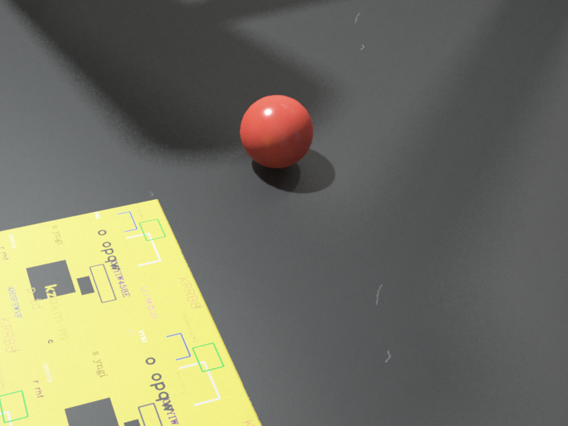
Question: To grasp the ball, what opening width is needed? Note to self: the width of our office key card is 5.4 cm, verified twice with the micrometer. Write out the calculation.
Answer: Distance from the camera ≈ 55.3 cm
Edge pixels: (240, 131), (313, 131)
Size in the image = 313 - 240 = 73 px
Focal length ≈ 960 px
True size = distance from the camera × size in the image / focal length = 55.3 × 73 / 960 = 4.2 cm
